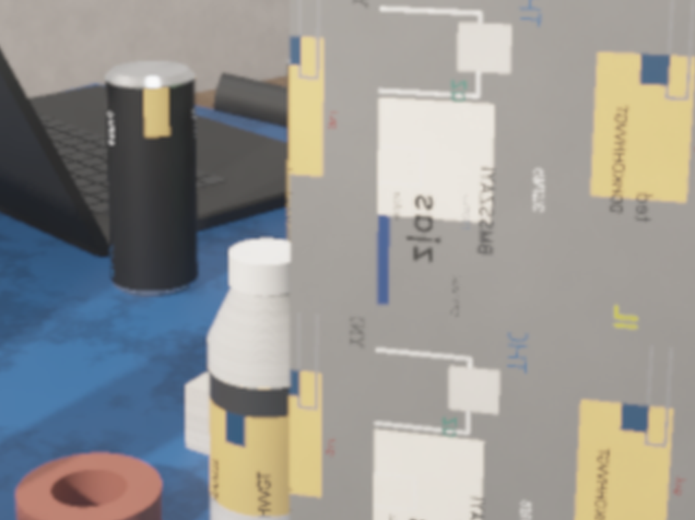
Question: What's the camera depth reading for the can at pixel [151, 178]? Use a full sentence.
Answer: Along the camera's viewing axis, the can at pixel [151, 178] is 851 mm out.

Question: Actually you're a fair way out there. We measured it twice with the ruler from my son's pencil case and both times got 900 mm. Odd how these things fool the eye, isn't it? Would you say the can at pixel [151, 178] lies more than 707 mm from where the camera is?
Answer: Yes.

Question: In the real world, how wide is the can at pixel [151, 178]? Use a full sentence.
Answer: The true width of the can at pixel [151, 178] is 54 mm.

